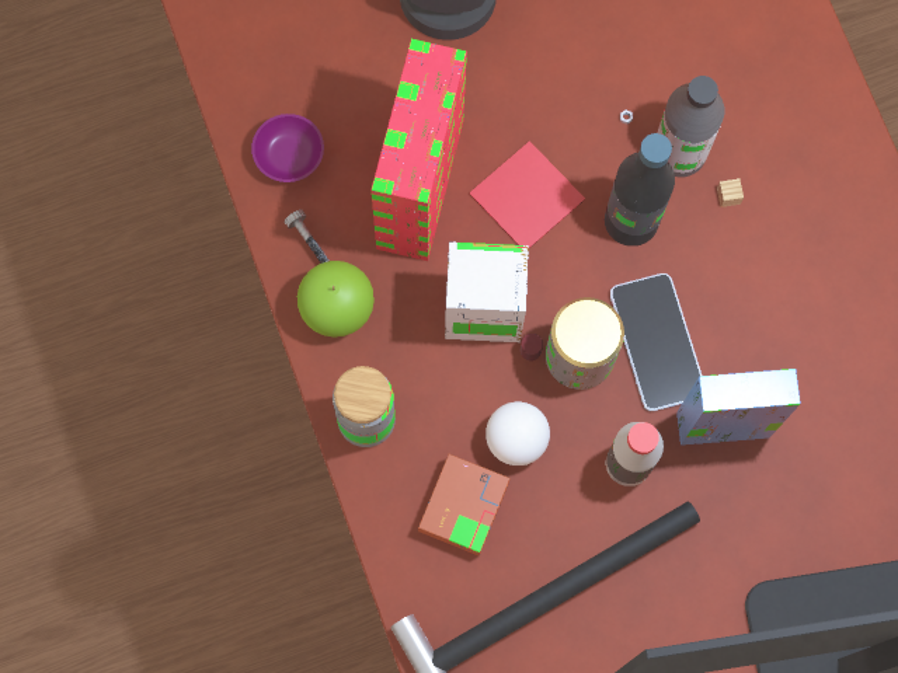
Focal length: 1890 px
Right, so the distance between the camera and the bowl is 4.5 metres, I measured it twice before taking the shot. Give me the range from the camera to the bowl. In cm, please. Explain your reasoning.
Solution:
Distance from the camera = 450.0 cm, as given
Answer: 450.0 cm
